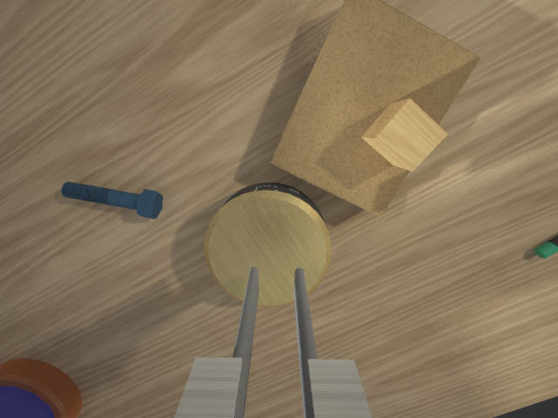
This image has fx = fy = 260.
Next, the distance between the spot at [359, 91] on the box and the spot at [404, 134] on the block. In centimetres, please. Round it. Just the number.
4

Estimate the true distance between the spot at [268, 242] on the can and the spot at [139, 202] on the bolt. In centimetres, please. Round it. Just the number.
9

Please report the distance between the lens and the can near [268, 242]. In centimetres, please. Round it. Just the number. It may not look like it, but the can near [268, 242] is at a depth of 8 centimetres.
8

